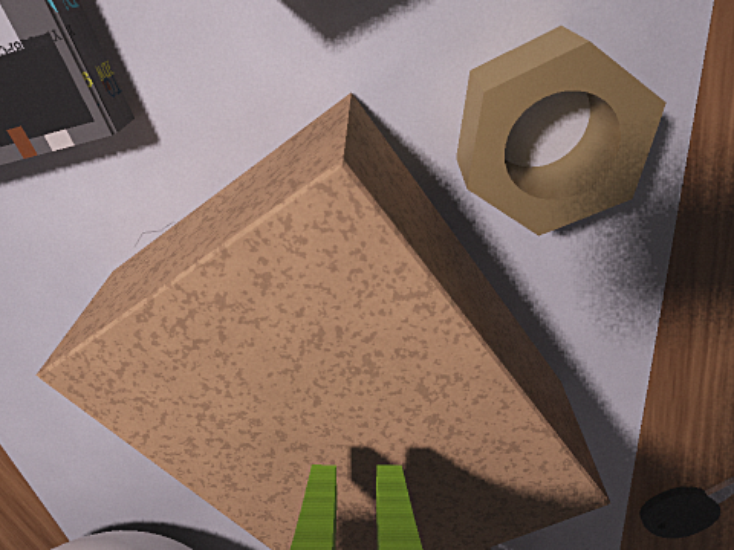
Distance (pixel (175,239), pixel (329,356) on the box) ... 5.3 cm.
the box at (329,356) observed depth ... 12.3 cm.
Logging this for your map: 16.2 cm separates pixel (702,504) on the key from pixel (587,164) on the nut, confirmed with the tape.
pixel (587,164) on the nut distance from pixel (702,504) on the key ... 16.2 cm.
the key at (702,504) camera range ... 22 cm.
